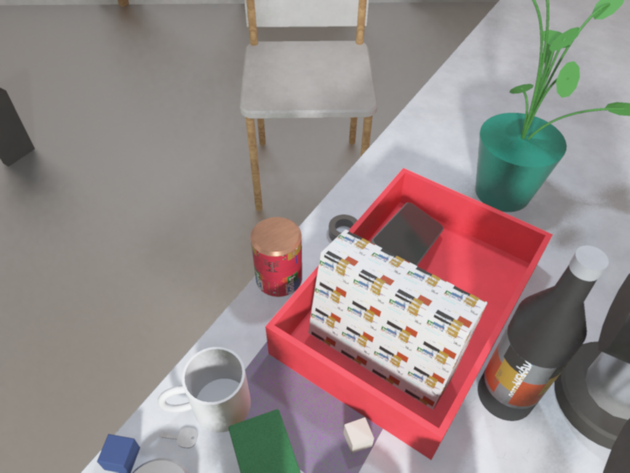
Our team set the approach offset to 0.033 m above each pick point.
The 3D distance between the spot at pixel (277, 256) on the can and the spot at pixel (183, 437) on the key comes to 0.266 m.
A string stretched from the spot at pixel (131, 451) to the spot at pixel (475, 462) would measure 0.428 m.
